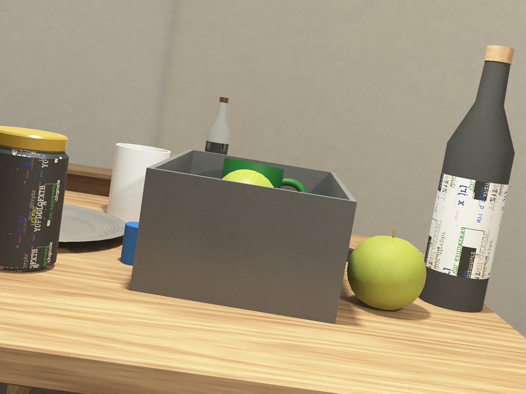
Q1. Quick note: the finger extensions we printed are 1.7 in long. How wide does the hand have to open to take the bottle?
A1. Approximately 2.9 in

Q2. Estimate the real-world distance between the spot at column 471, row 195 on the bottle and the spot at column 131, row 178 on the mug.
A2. Approximately 18.4 in

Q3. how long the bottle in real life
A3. Approximately 11.9 in

